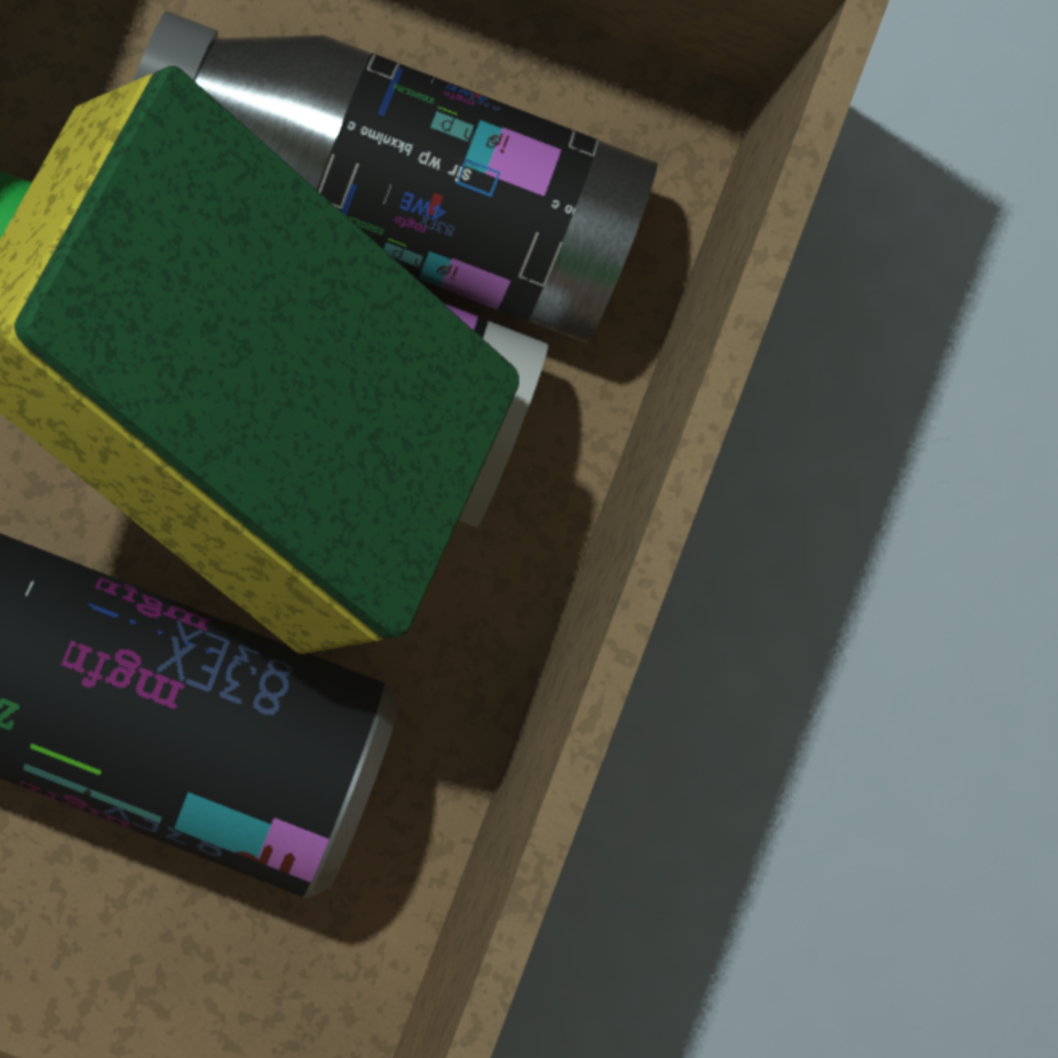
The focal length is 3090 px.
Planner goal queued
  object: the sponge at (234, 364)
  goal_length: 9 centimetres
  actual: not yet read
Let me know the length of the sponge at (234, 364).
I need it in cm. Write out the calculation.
Distance ≈ 65.1 cm
Edges: (27, 190), (451, 531)
Span in the image = √((451 − 27)² + (531 − 190)²) = 544 px
True span = distance × span in the image ÷ focal length = 65.1 × 544 ÷ 3090 = 11.5 cm
